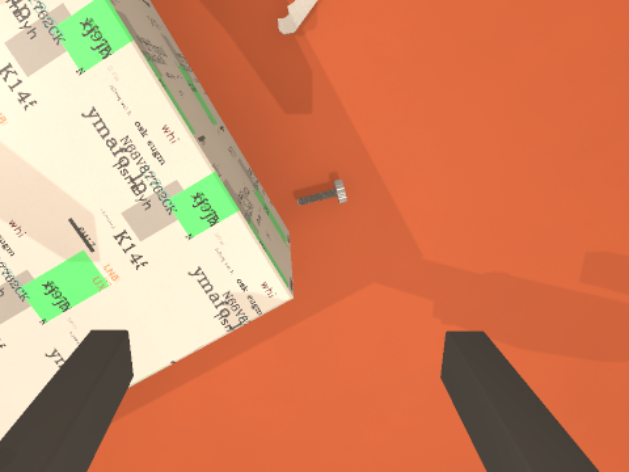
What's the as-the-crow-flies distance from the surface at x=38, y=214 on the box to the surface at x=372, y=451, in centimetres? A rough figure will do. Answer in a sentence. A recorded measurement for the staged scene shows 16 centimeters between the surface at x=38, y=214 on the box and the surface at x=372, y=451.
As the crow flies, the surface at x=38, y=214 on the box to the surface at x=372, y=451 is 16 centimeters.
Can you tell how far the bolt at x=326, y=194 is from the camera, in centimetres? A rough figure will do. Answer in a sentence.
The bolt at x=326, y=194 has a depth from the camera of 17 centimeters.
